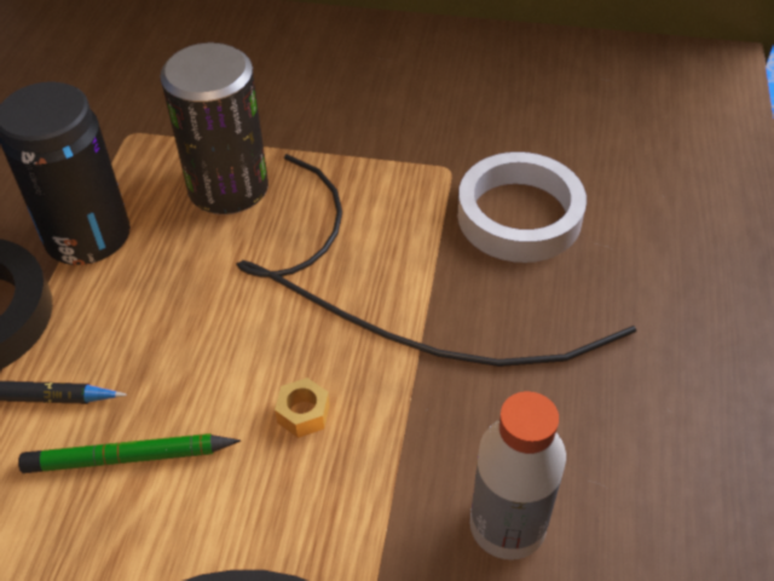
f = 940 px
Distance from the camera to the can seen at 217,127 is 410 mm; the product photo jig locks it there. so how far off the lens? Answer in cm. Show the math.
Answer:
Distance from the camera = 41.0 cm (your figure)
There's nothing to calculate: the depth is 41.0 cm.
